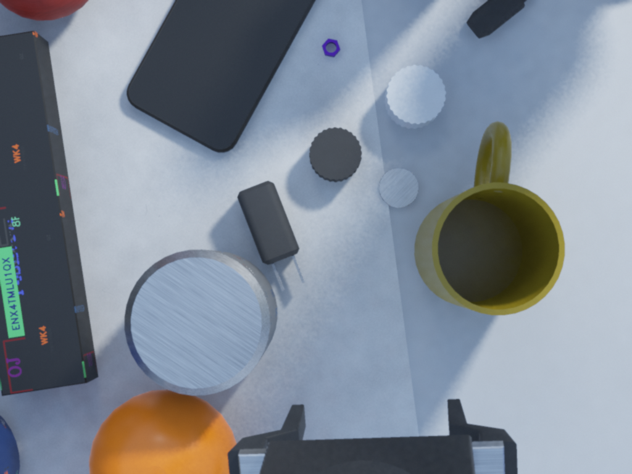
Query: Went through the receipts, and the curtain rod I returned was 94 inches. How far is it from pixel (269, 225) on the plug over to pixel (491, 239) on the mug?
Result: 5.2 inches
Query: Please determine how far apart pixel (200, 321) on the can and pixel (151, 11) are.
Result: 8.5 inches
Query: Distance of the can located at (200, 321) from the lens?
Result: 23.6 inches
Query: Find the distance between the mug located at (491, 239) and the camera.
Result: 27.9 inches
